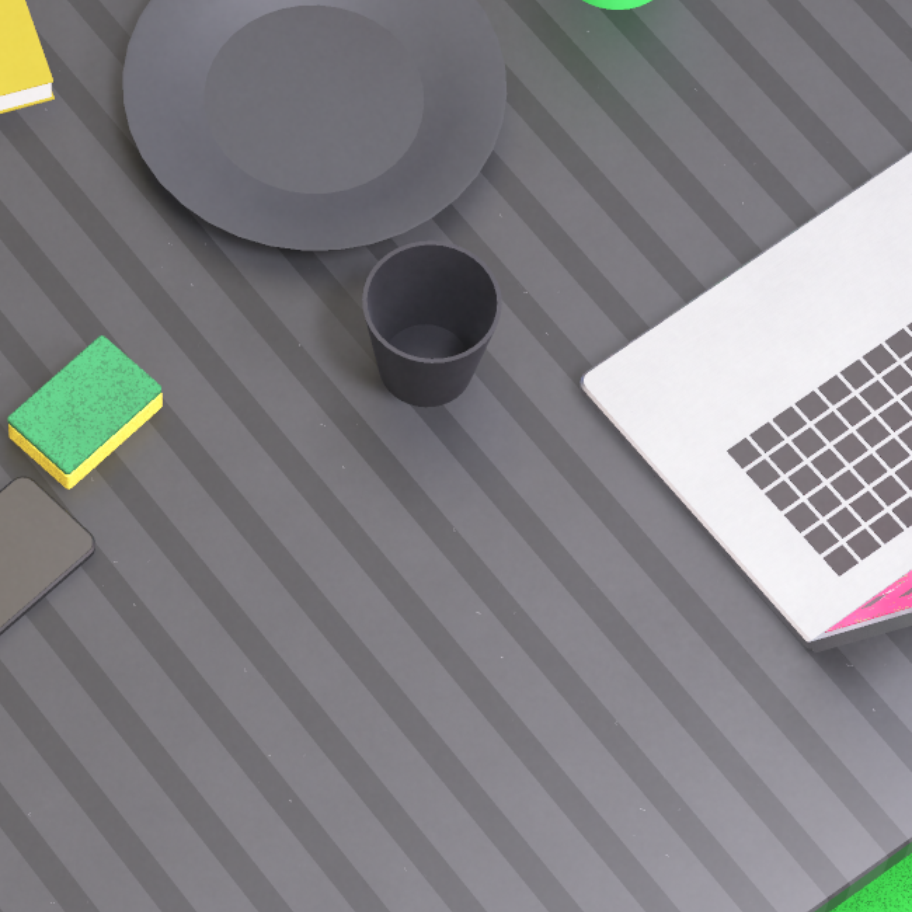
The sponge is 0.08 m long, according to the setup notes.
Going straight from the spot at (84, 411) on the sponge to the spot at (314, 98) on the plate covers 0.26 m.
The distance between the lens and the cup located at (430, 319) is 2.53 m.
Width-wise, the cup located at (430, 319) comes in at 0.08 m.
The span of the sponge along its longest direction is 0.08 m.
